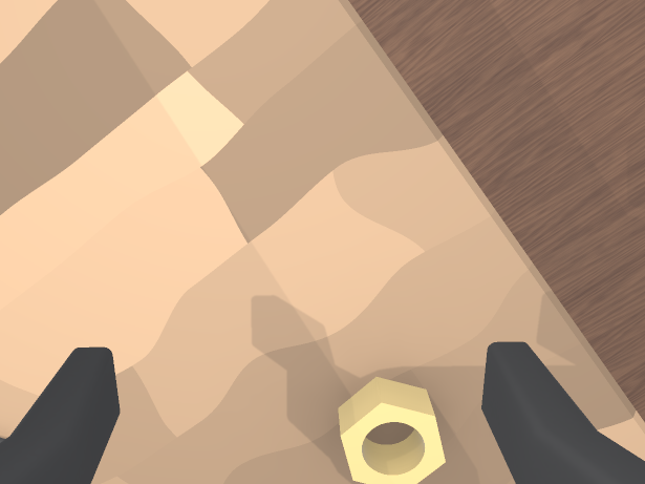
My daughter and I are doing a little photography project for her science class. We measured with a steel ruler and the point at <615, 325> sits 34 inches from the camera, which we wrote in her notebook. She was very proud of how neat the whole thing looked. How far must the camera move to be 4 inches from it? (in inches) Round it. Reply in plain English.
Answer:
That would be 30 inches.
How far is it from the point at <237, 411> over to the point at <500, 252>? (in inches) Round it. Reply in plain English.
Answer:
It comes to 3 inches.
